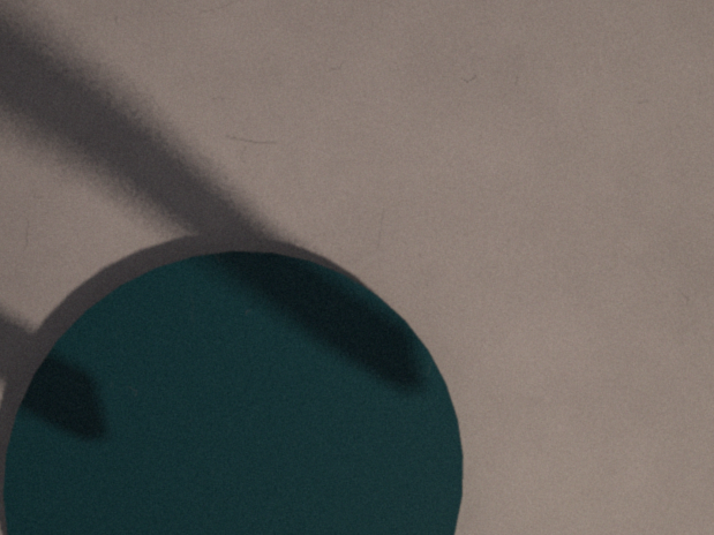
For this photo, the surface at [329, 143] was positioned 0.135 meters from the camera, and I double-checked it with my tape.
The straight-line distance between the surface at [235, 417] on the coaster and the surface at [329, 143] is 0.063 meters.
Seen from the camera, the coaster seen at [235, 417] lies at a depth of 0.127 meters.
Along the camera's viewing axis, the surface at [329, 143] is 0.135 meters out.
